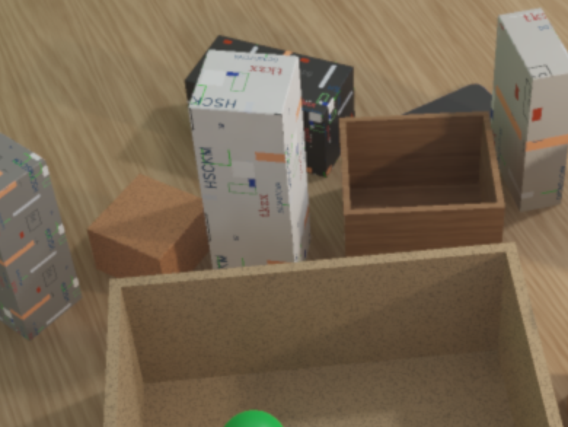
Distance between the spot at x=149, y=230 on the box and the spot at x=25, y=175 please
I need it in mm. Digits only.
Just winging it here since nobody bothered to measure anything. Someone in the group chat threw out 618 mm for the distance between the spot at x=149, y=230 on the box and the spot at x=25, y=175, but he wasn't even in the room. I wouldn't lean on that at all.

138

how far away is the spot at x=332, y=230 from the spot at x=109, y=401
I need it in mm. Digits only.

326

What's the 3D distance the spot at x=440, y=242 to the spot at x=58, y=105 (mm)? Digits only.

434

